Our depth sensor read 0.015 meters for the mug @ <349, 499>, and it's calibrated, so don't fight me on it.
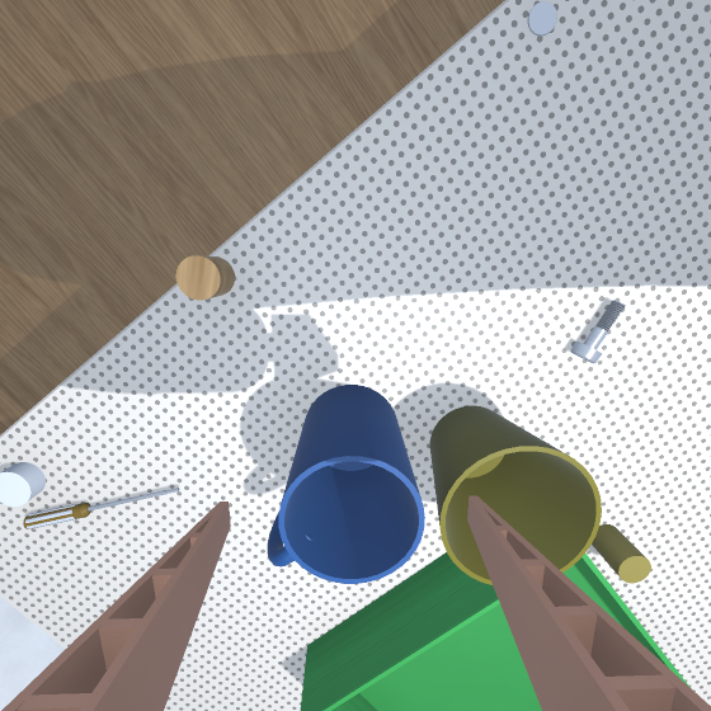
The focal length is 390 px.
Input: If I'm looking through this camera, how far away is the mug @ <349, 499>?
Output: It looks closer to 0.275 meters, so I'd double-check that 0.015 meters.
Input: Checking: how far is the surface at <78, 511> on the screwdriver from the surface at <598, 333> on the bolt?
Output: ~0.423 meters
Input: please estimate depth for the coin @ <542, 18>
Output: ~0.244 meters
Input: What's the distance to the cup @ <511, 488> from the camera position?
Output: ~0.29 meters
